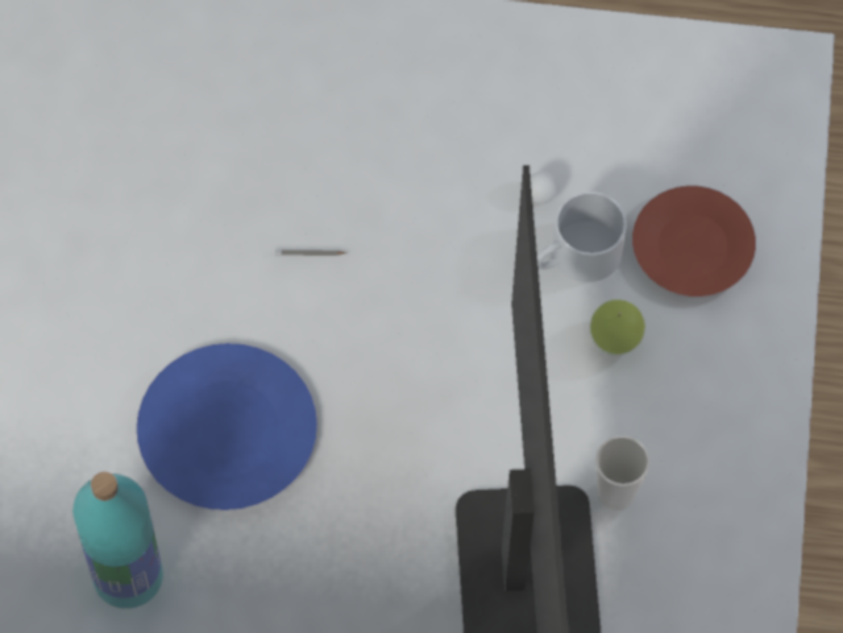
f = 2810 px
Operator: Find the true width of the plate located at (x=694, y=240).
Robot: 0.16 meters.
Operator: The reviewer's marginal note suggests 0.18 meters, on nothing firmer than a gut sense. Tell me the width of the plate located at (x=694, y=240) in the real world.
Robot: 0.16 meters.
